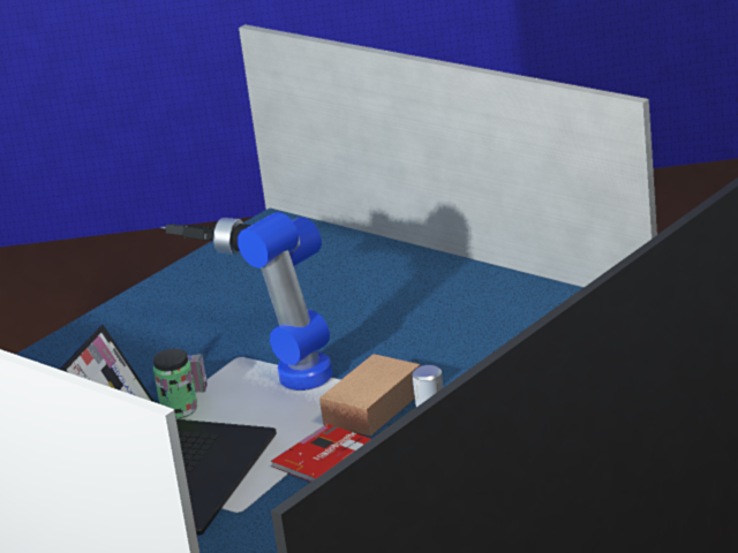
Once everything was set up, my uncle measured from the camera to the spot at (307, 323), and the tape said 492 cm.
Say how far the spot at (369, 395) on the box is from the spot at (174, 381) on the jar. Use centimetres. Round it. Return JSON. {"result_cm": 45}
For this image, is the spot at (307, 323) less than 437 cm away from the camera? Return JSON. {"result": false}
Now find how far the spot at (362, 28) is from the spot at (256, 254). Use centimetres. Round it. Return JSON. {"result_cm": 279}
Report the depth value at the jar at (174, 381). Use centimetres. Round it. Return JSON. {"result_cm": 485}
